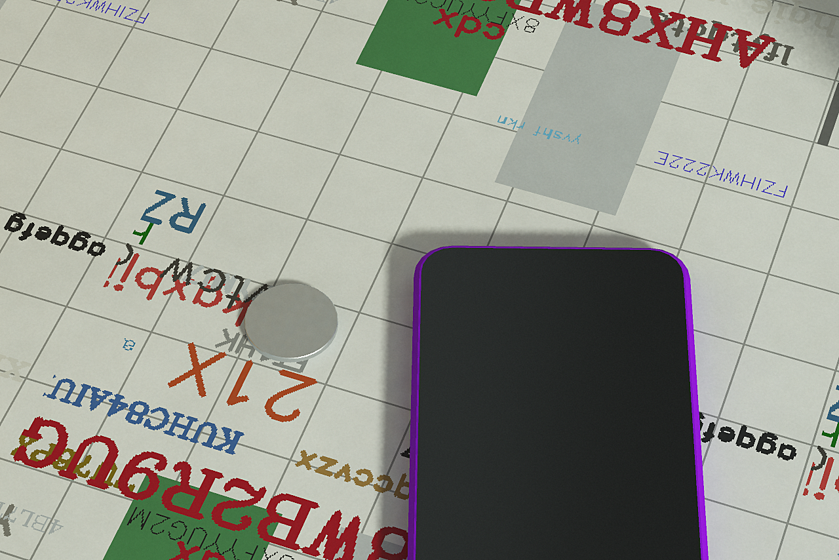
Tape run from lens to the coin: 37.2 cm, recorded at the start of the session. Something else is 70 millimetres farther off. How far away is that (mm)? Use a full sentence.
That comes to 442 millimetres.
